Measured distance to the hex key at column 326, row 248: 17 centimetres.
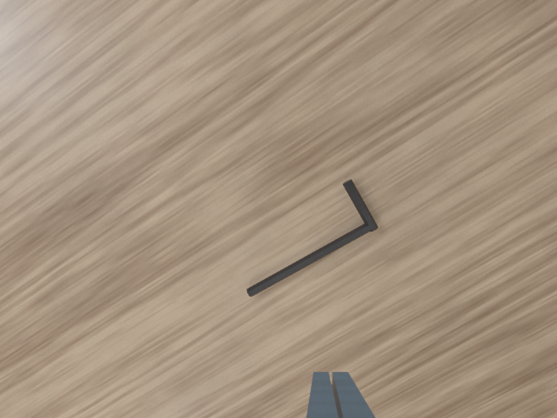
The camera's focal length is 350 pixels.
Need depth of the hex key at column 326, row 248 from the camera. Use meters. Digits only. 0.17
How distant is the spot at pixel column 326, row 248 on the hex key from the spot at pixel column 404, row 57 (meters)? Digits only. 0.095
